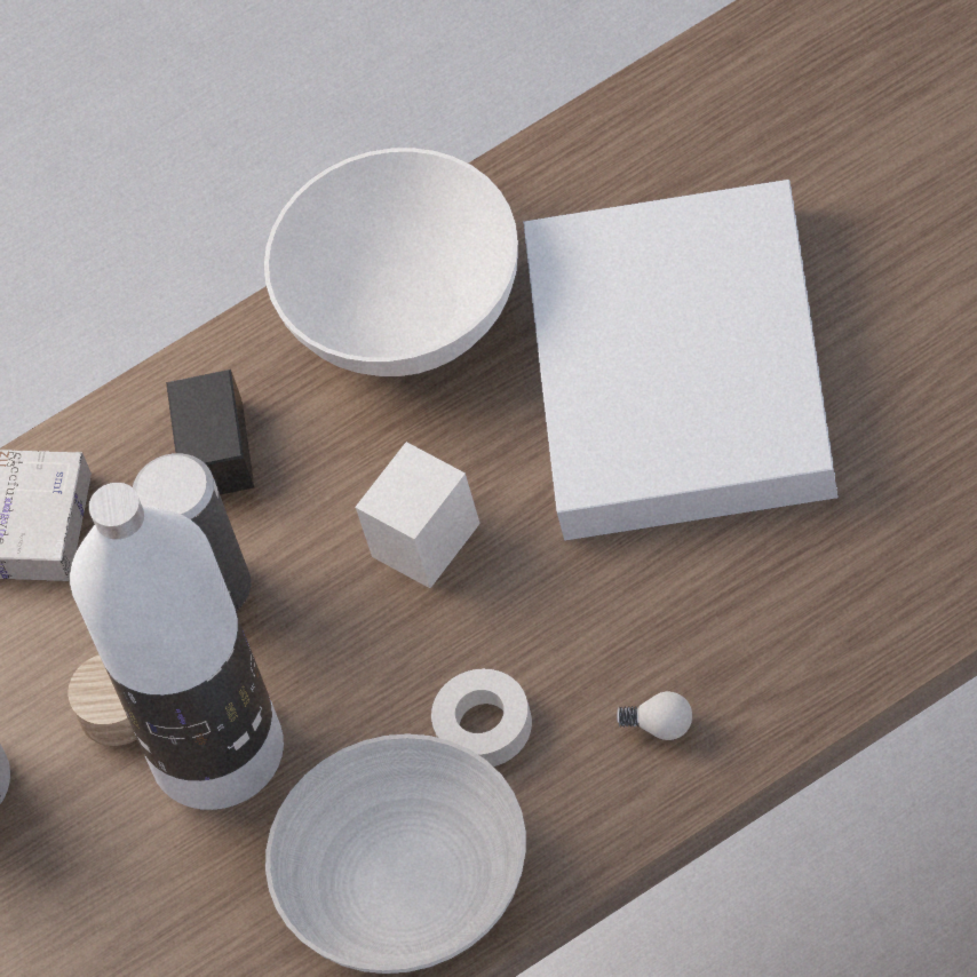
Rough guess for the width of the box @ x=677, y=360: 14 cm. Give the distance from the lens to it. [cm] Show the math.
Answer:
Real size ≈ 18.2 cm
Endpoints: (542, 380), (814, 338)
Size in the image = √((814 − 542)² + (380 − 338)²) = 275 px
Focal length ≈ 4890 px
Distance = focal length × real size / size in the image = 4890 × 18.2 / 275 = 323.6 cm
